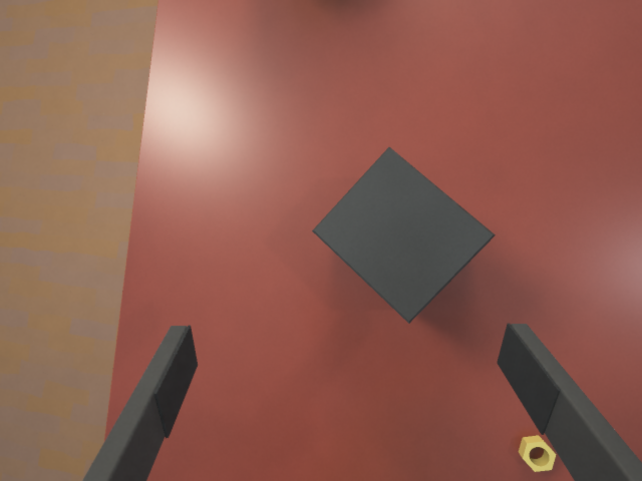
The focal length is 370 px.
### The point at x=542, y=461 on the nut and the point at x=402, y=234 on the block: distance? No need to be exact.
Approximately 13 centimetres

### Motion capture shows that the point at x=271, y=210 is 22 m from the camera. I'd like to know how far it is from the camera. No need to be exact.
About 22 centimetres, going by the photo. Is 22 m a typo?

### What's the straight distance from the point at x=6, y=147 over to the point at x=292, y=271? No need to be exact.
Approximately 181 centimetres

